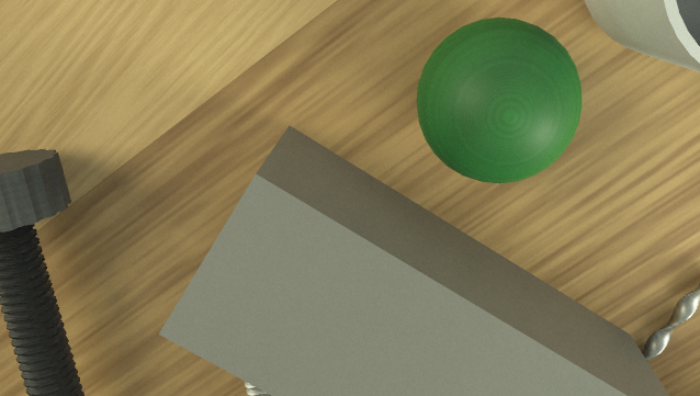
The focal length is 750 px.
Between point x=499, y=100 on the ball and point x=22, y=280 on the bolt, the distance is 186 mm.
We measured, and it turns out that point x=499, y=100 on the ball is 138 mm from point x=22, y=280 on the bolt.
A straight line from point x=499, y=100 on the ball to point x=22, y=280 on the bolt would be 138 mm long.
